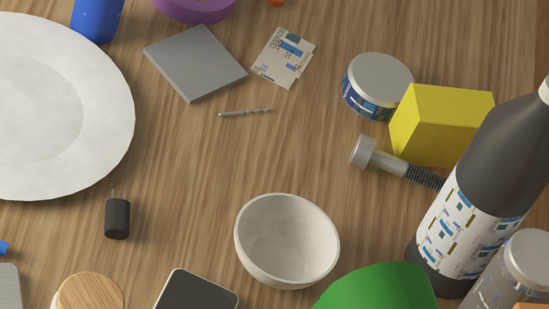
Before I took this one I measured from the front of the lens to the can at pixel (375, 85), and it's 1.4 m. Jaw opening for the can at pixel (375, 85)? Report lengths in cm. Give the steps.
Depth = 140.0 cm, as given
Edges: (348, 67), (400, 101)
Size in the image = √((400 - 348)² + (101 - 67)²) = 62 px
Focal length ≈ 1400 px
True size = depth × size in the image / focal length = 140.0 × 62 / 1400 = 6.2 cm
